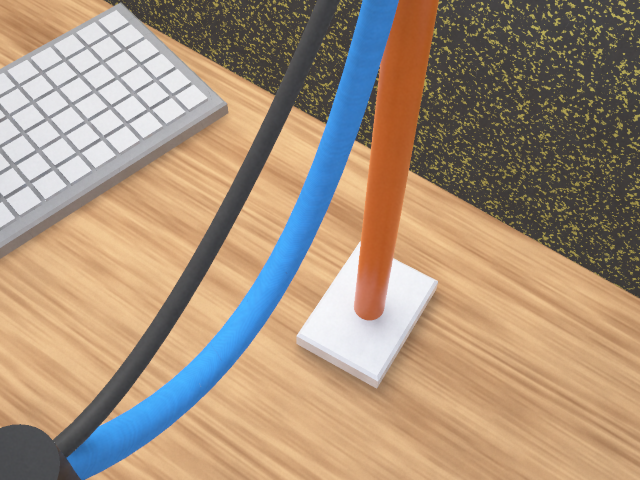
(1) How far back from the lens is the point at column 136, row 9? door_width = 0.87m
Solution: 1.02m
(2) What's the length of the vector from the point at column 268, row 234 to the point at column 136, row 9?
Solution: 0.558m
